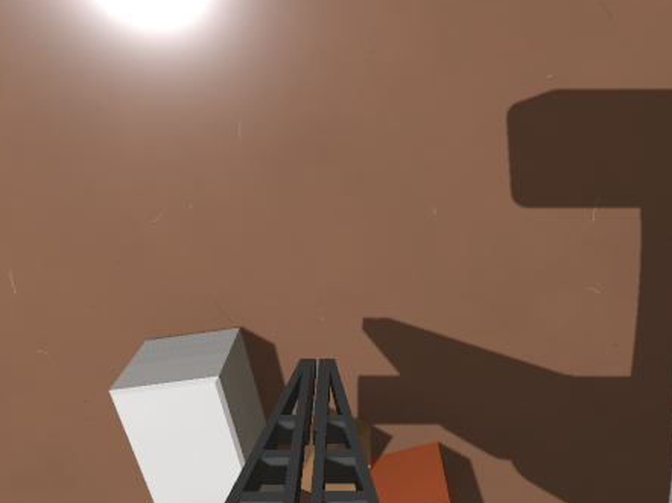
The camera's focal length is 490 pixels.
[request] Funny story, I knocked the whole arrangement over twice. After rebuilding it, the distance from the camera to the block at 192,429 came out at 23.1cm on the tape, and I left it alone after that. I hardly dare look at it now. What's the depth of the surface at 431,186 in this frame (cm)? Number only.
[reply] 22.7
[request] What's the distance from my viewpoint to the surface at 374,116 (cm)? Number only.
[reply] 21.6
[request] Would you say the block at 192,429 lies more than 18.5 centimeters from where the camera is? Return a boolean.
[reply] True
